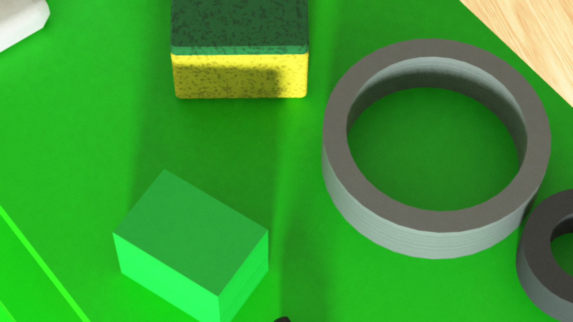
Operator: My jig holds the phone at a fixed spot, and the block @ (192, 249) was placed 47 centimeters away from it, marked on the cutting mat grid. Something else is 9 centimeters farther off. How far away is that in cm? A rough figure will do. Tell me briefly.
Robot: It works out to 56 centimeters.
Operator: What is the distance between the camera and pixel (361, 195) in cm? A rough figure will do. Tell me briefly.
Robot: The camera is separated from pixel (361, 195) by 49 centimeters.
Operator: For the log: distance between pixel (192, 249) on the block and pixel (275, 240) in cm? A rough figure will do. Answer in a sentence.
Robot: The straight-line distance between pixel (192, 249) on the block and pixel (275, 240) is 5 centimeters.
